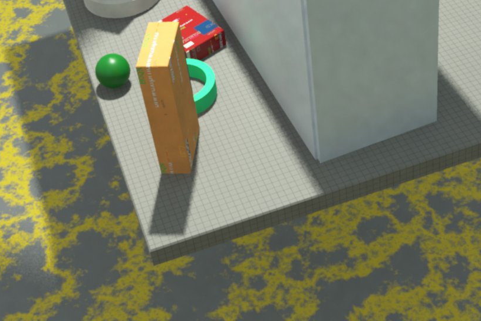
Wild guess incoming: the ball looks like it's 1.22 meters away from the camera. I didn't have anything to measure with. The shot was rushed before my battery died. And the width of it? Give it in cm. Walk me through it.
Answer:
Distance from the camera ≈ 139.9 cm
Opposite edges: (95, 70), (129, 70)
Size in the image = 129 - 95 = 34 px
Focal length ≈ 1000 px
Actual size = distance from the camera · size in the image / focal length = 139.9 · 34 / 1000 = 4.8 cm
